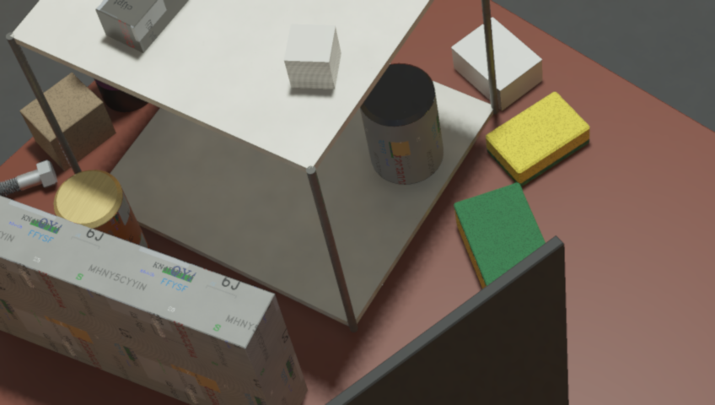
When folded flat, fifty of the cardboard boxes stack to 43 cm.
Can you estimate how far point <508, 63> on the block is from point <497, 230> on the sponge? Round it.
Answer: 20 cm
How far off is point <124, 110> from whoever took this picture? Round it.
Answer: Somewhere near 168 cm.
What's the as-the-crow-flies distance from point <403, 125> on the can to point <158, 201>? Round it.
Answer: Just about 28 cm.
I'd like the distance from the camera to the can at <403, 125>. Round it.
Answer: About 149 cm from the camera.
